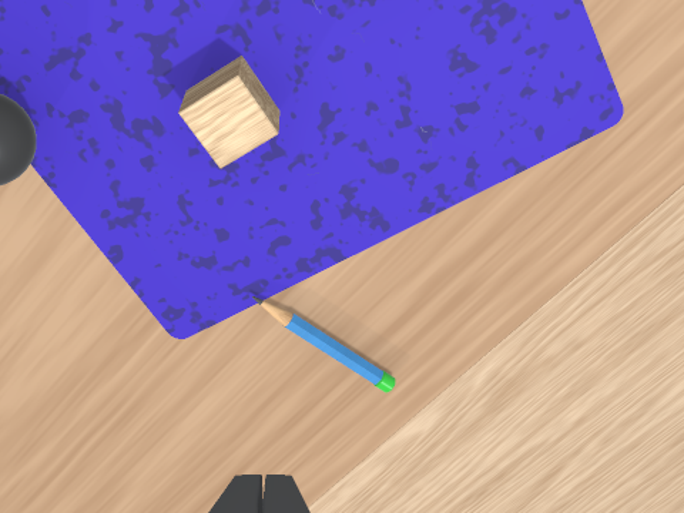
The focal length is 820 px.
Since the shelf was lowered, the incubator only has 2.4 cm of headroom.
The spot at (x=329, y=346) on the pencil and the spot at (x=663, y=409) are 143.8 cm apart.
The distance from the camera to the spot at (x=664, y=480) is 179.4 cm.
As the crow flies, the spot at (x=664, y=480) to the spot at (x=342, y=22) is 169.7 cm.
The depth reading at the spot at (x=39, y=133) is 38.7 cm.
